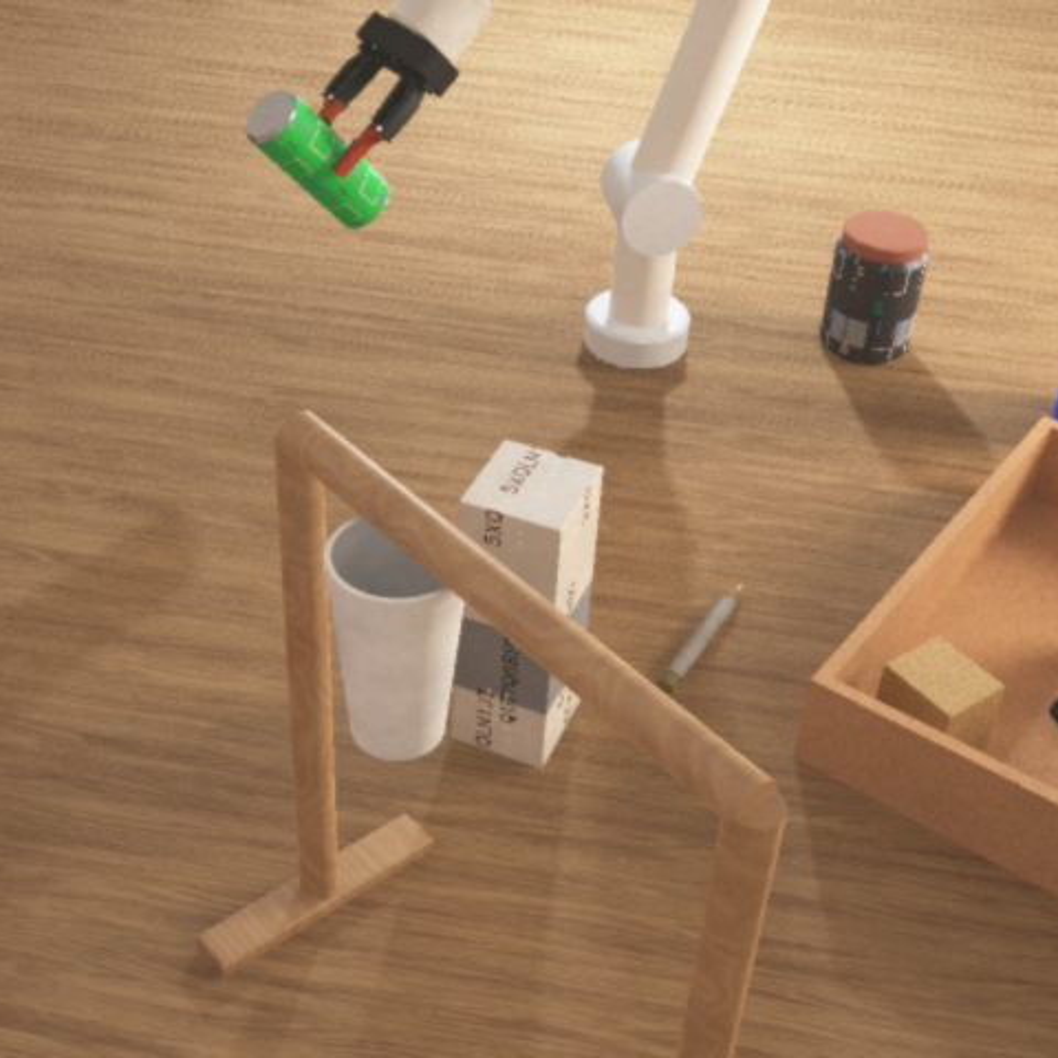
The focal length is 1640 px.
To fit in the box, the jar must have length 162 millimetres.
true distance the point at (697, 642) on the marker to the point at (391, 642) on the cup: 512 millimetres
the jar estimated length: 138 millimetres
